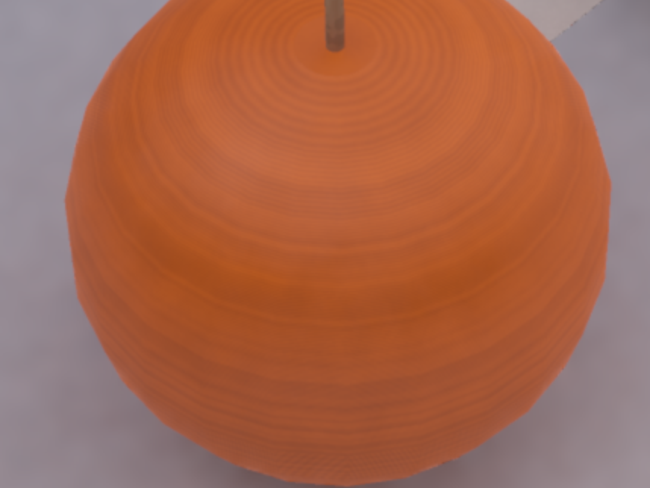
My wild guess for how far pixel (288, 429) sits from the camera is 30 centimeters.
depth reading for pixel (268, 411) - 41 centimeters.
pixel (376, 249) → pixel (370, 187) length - 0.8 centimeters.
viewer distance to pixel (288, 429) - 41.3 centimeters.
